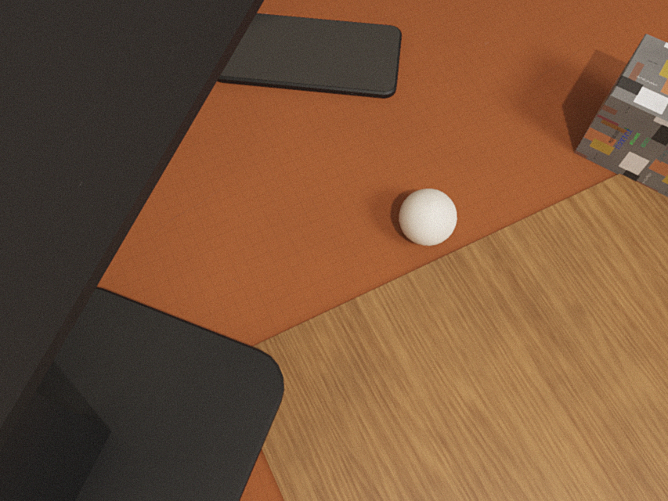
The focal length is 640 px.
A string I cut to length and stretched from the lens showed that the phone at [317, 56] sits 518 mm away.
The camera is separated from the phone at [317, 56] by 518 mm.
